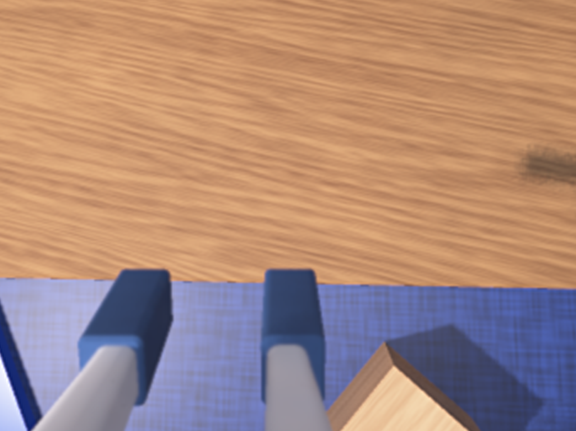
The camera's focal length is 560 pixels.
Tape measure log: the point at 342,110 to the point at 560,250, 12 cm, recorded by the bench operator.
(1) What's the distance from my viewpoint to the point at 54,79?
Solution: Roughly 29 cm.
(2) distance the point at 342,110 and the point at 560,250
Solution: 12 cm.
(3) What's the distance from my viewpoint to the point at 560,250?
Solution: Roughly 26.4 cm.
